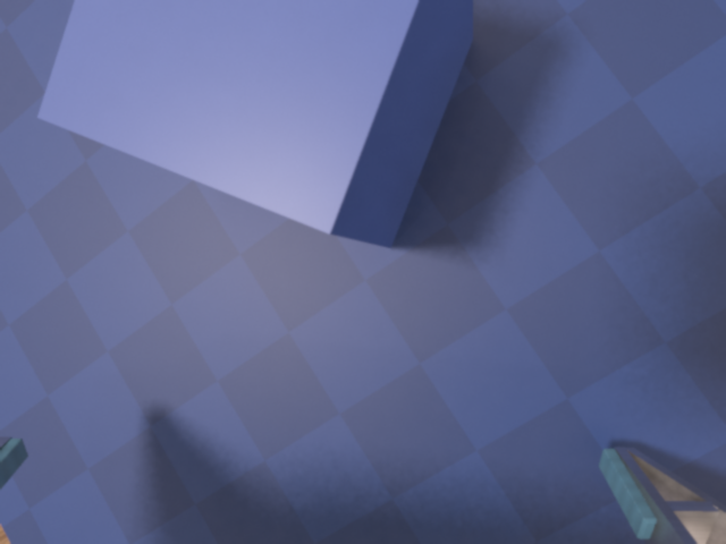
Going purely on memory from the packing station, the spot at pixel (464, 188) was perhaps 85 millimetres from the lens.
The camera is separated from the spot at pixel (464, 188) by 103 millimetres.
